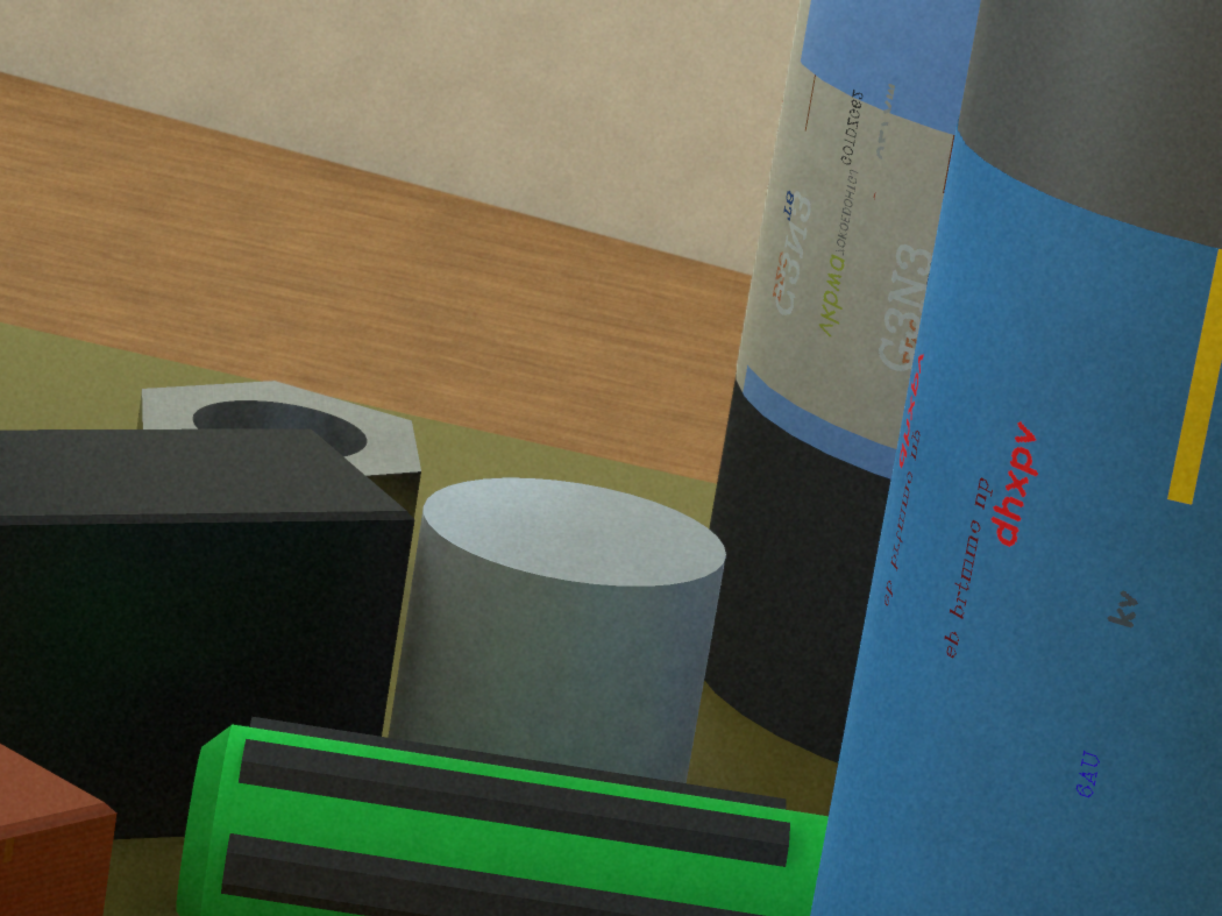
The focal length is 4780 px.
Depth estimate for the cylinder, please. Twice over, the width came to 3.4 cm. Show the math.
Actual size ≈ 3.4 cm, as given
Opposite edges: (410, 599), (709, 645)
Size in the image = sqrt((709 - 410)^2 + (645 - 599)^2) = 303 px
Depth = focal length * actual size / size in the image = 4780 * 3.4 / 303 = 53.6 cm
